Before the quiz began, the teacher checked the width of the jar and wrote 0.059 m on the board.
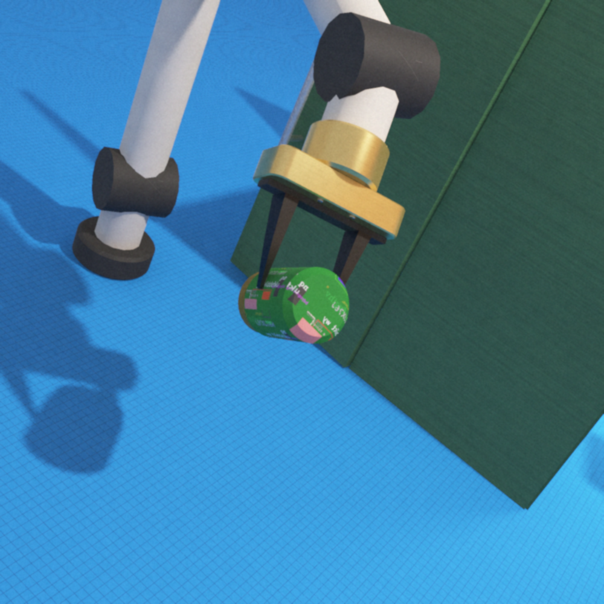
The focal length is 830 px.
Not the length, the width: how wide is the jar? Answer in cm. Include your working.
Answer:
True size: about 5.9 cm (as stated)
Answer: 5.9 cm
